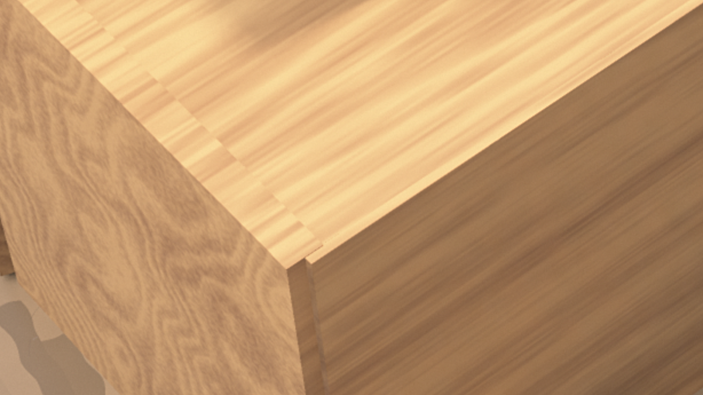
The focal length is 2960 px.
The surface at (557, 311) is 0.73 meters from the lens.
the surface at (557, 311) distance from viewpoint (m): 0.73
